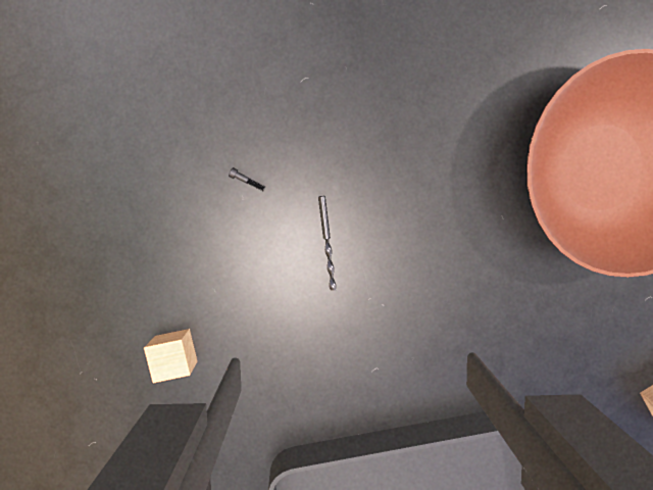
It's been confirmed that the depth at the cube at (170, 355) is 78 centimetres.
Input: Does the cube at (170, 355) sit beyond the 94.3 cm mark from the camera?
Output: nope
